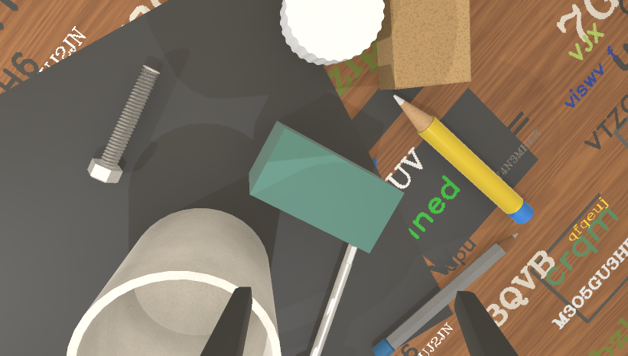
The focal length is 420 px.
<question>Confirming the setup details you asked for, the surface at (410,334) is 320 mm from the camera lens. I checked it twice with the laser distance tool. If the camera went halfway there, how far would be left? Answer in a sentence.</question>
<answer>Going by the figure you gave, it's 160 mm.</answer>
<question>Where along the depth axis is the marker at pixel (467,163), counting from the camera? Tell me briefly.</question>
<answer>295 mm.</answer>
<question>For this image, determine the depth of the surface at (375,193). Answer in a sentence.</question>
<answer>It's 238 mm away.</answer>
